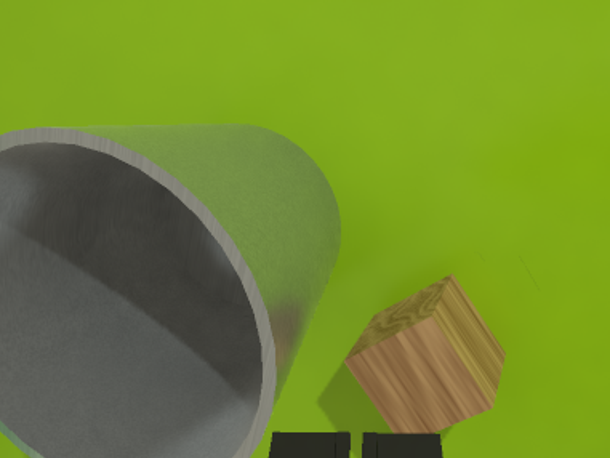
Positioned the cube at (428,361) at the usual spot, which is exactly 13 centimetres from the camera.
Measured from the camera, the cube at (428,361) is 13 centimetres away.
